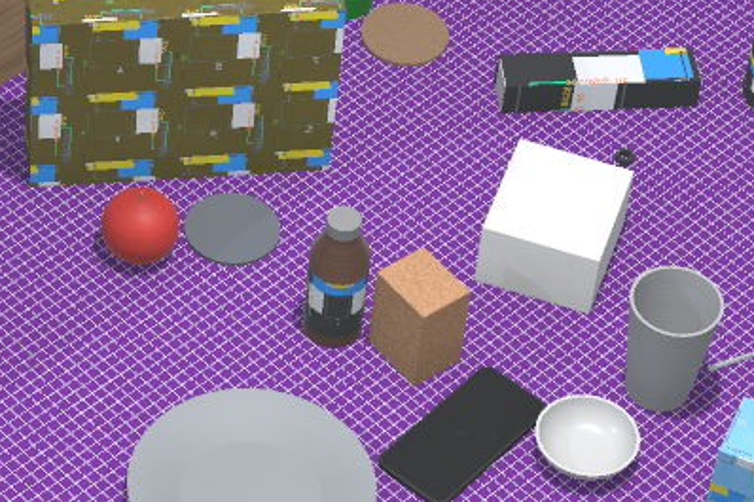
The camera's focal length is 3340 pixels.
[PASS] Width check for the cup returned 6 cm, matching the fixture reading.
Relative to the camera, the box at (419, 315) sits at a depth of 241 cm.
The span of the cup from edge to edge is 6 cm.
